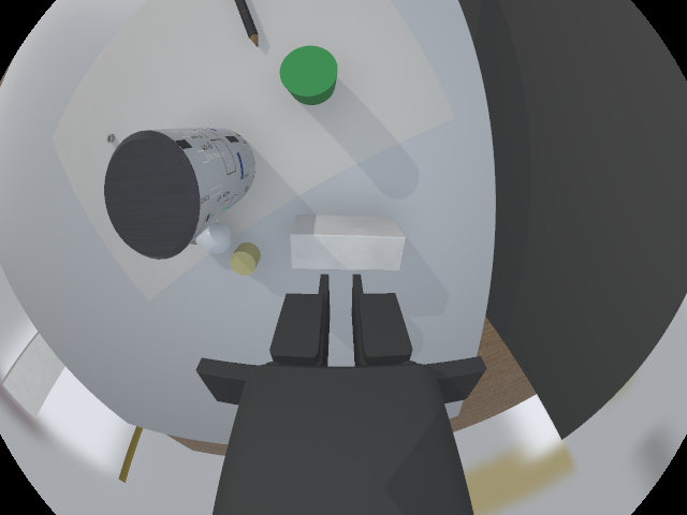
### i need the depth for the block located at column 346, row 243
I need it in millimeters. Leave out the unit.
181

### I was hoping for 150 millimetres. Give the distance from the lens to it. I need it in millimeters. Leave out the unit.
181

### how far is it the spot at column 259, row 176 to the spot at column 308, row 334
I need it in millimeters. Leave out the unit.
173

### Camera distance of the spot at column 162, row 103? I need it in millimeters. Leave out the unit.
149

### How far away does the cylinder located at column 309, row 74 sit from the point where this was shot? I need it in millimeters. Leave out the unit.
124

